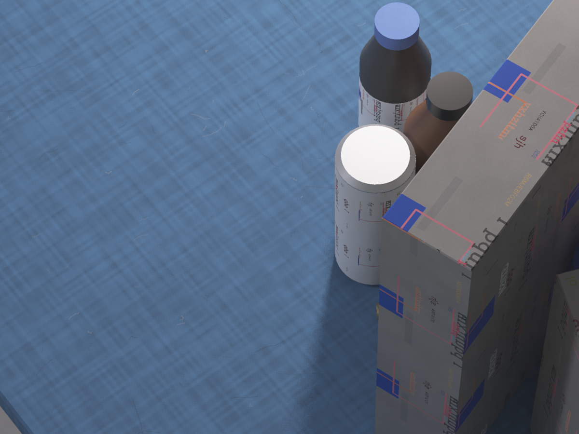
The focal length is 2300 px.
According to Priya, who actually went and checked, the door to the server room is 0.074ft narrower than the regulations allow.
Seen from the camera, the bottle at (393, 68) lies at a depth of 5ft.
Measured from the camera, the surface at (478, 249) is 4ft away.
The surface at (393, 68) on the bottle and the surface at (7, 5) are 1ft apart.
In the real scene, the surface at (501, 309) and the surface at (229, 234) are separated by 1ft, point to point.
